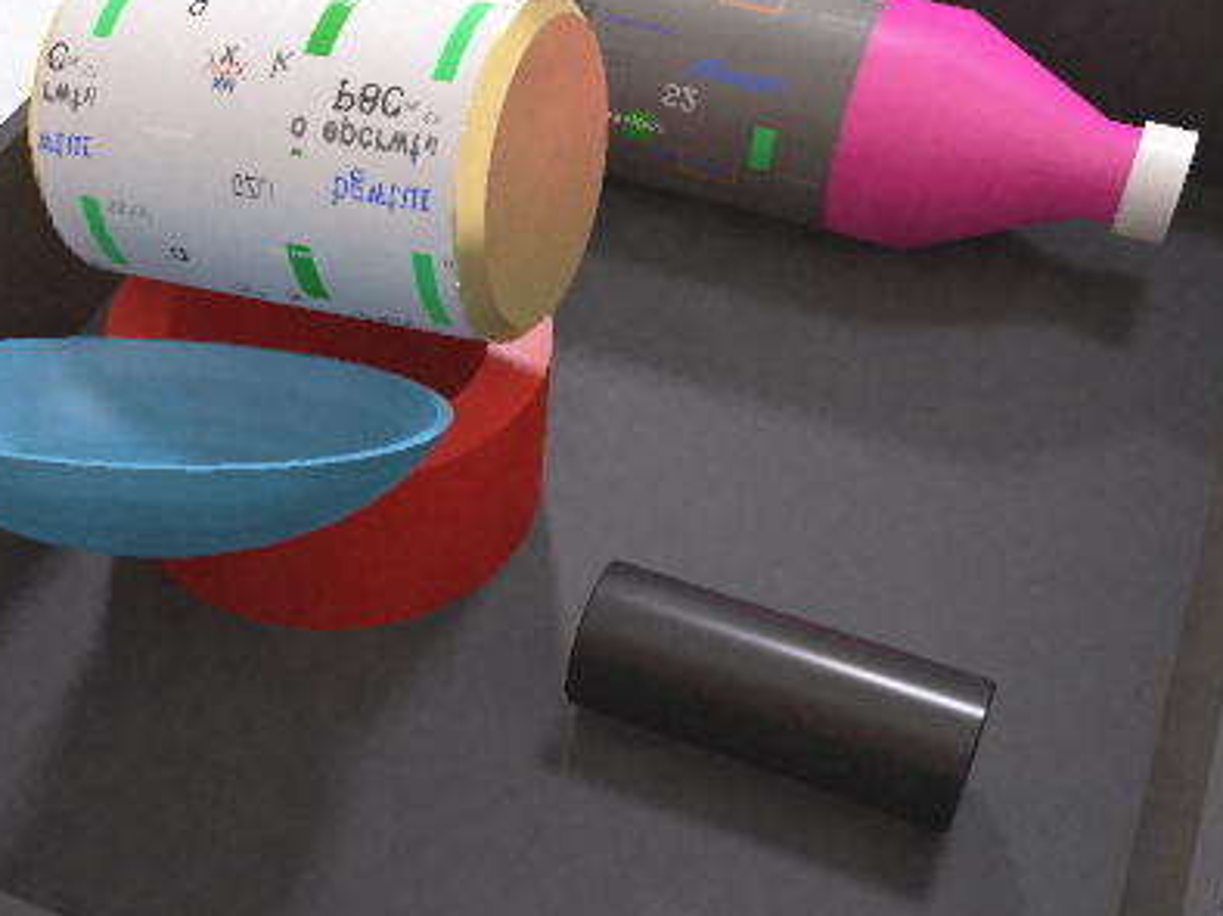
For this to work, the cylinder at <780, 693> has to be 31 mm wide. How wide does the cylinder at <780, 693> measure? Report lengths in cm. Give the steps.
Depth ≈ 40.3 cm
Opposite edges: (751, 764), (799, 620)
Span in the image = sqrt((799 - 751)^2 + (764 - 620)^2) = 152 px
Focal length ≈ 1930 px
Physical span = depth * span in the image / focal length = 40.3 * 152 / 1930 = 3.2 cm
